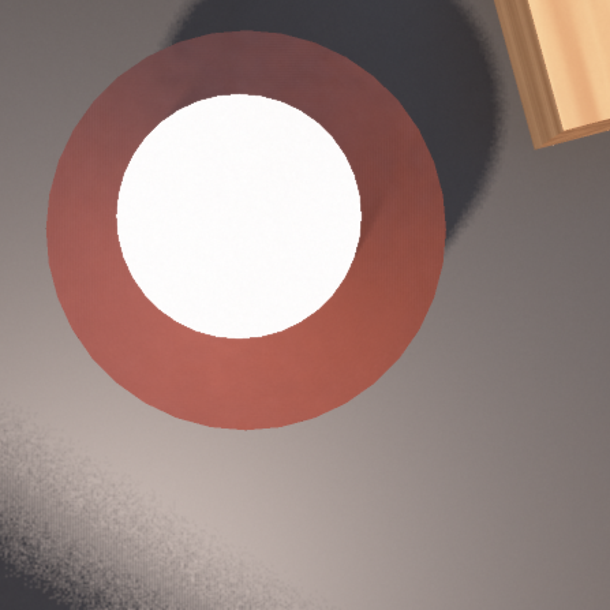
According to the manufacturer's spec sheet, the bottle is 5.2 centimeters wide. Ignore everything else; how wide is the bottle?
5.2 centimeters
